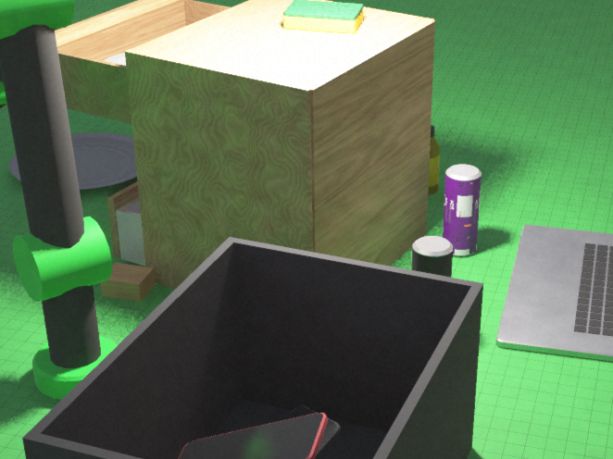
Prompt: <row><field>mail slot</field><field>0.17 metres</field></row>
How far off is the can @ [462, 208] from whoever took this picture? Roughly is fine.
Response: about 1.68 metres

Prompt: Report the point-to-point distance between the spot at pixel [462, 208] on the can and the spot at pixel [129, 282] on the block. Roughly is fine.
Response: about 0.49 metres

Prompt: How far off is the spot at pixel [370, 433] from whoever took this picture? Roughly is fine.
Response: about 1.33 metres

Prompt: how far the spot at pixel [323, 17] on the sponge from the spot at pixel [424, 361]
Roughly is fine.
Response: about 0.55 metres

